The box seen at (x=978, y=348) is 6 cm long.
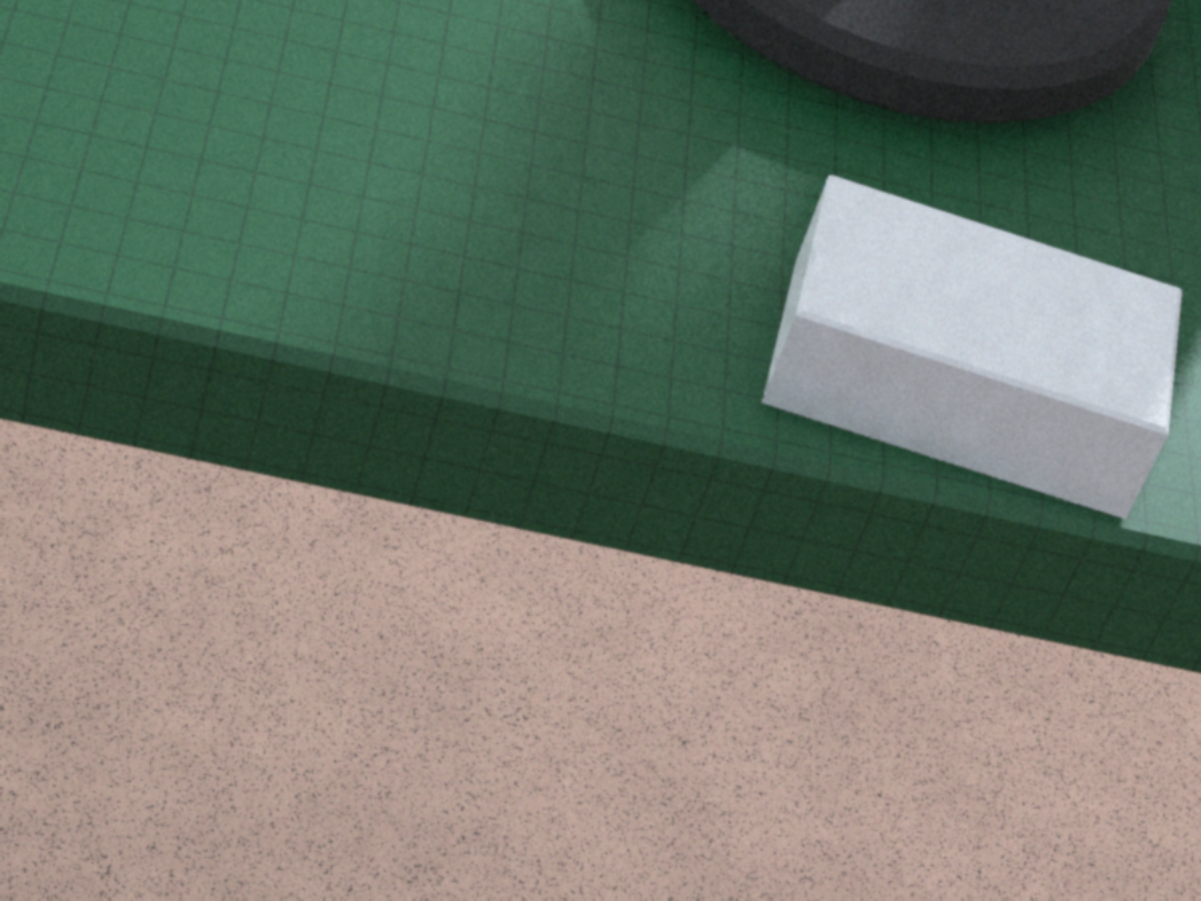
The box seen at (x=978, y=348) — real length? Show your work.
Actual span = 6.0 cm (your figure)
Answer: 6.0 cm
